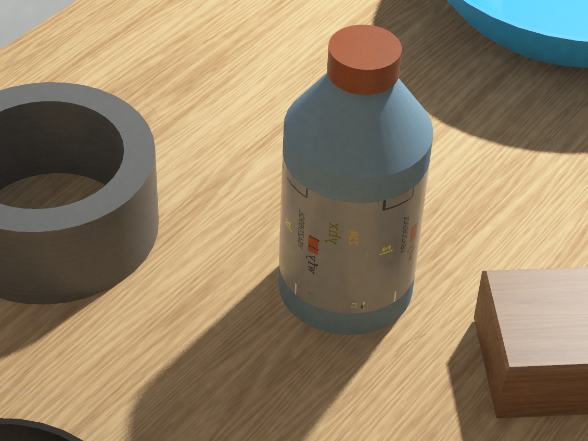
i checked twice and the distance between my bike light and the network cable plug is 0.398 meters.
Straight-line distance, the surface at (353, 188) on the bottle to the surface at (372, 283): 0.06 meters.
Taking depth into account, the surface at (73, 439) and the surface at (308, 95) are 0.172 meters apart.
